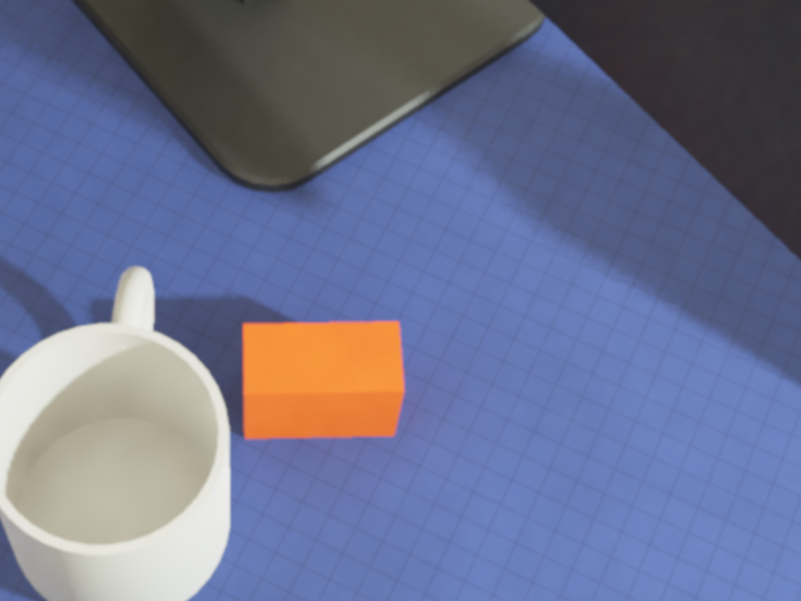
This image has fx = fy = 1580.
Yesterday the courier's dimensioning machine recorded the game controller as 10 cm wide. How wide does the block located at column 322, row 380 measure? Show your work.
Distance from the camera ≈ 55.6 cm
Edges: (243, 381), (402, 378)
Size in the image = √((402 − 243)² + (381 − 378)²) = 159 px
Physical size = distance from the camera × size in the image ÷ focal length = 55.6 × 159 ÷ 1580 = 5.6 cm
